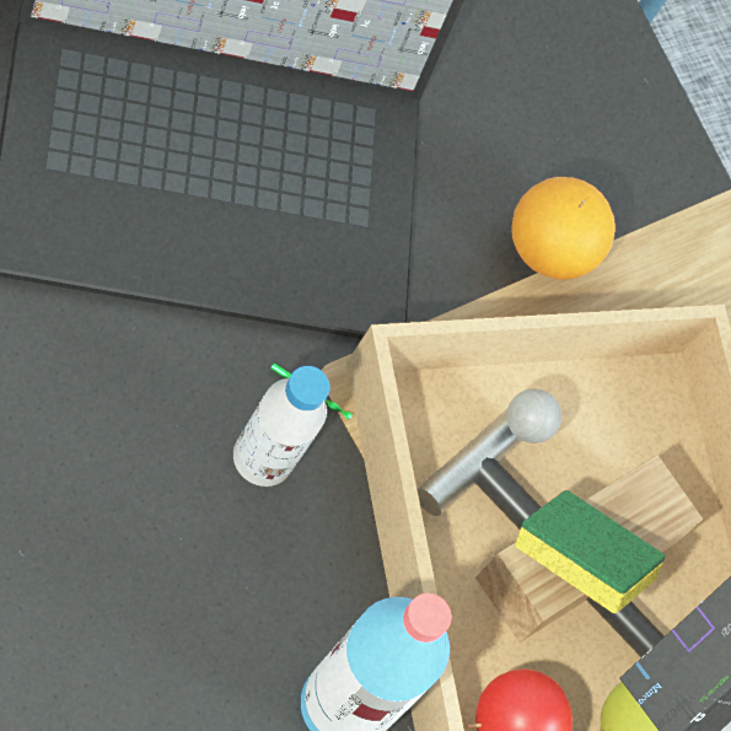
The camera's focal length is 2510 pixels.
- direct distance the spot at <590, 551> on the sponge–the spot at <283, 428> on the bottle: 25 centimeters
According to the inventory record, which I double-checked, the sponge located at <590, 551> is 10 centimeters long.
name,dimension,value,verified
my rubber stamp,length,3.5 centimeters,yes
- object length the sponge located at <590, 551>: 10 centimeters
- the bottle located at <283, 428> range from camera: 184 centimeters
